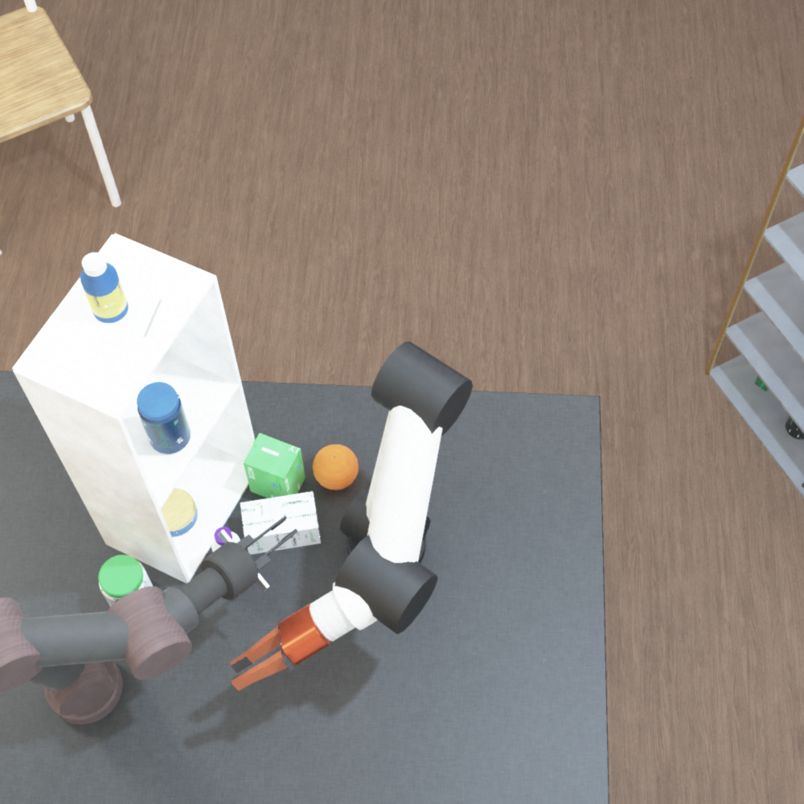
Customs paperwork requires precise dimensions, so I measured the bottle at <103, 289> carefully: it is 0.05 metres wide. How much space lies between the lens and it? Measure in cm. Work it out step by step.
True span ≈ 5.0 cm (given)
Edge pixels: (85, 294), (119, 281)
Span in pixels = √((119 - 85)² + (294 - 281)²) = 36 px
Focal length ≈ 1300 px
Distance from the camera = focal length × true span / span in pixels = 1300 × 5.0 / 36 = 180.6 cm
